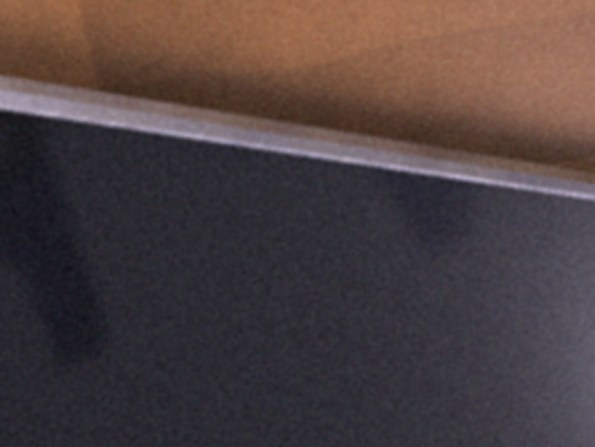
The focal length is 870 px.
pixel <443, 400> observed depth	15.8 cm
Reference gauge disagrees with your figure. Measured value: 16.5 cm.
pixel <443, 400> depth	16.5 cm
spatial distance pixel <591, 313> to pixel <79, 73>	10 cm
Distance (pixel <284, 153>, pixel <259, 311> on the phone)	2.9 cm
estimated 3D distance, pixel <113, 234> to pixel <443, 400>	7.1 cm
